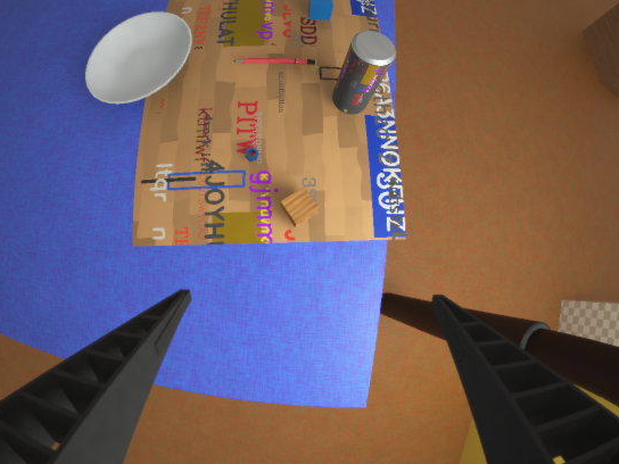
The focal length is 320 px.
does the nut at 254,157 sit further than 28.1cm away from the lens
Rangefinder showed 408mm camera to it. yes
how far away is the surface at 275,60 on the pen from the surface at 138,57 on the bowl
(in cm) 22.9cm
